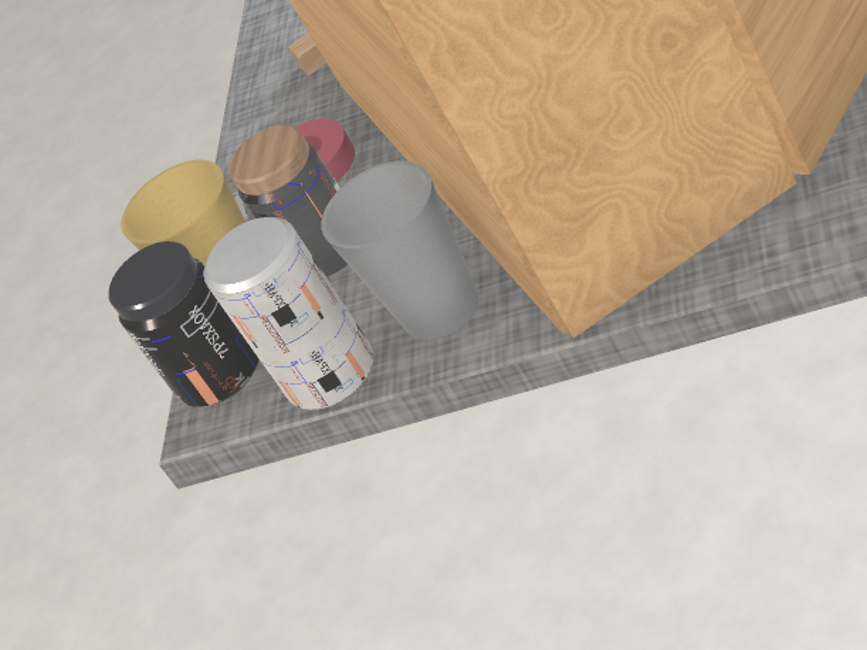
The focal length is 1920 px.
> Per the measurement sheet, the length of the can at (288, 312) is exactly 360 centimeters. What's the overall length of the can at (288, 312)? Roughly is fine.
It looks closer to 13 centimeters, so I'd double-check that 360 centimeters.
